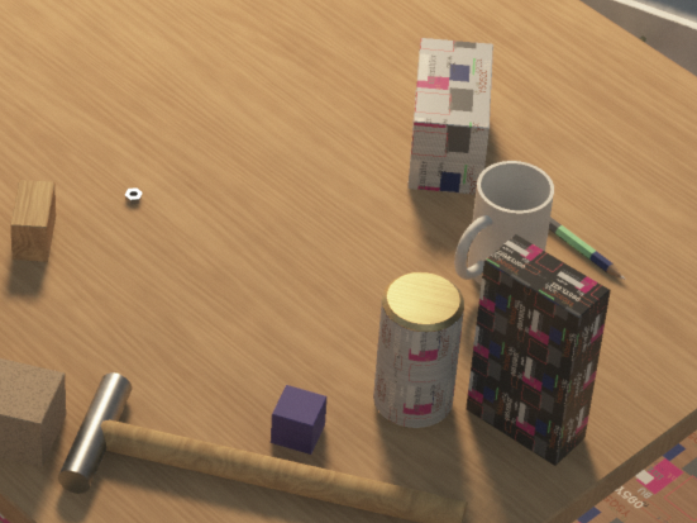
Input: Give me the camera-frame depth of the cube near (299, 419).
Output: 2.1 meters
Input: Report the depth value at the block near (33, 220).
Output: 2.2 meters
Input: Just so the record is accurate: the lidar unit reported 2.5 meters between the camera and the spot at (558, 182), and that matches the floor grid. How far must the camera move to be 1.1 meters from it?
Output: 1.4 meters
